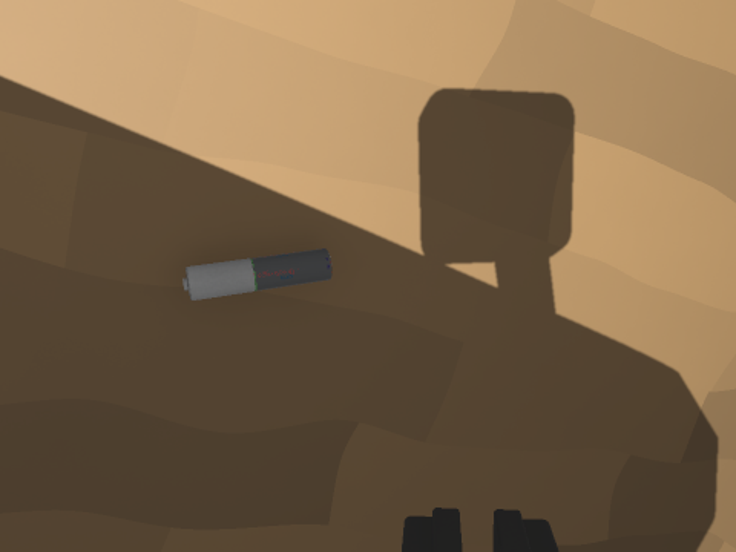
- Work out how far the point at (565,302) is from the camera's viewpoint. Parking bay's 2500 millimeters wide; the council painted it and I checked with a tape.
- About 251 millimeters.
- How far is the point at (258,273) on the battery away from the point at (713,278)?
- About 203 millimeters, straight-line.
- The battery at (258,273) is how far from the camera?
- 198 millimeters, roughly.
